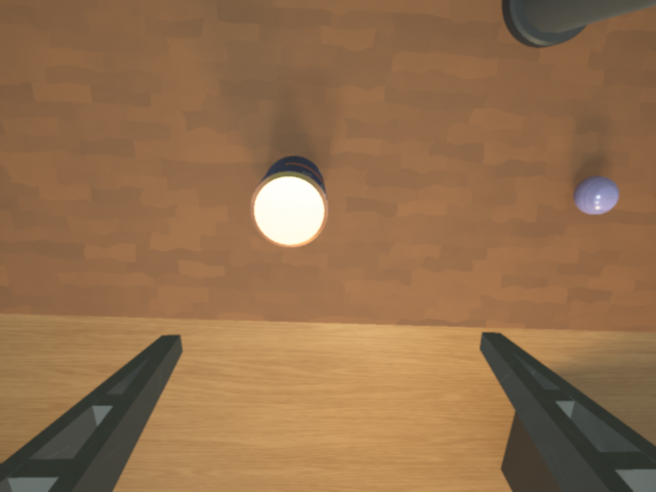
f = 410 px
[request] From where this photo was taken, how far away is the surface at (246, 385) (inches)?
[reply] In camera coordinates, the surface at (246, 385) has a depth of 64.5 inches.
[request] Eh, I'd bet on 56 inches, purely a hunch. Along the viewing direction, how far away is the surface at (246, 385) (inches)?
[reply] Measured from the camera, the surface at (246, 385) is 64.5 inches away.
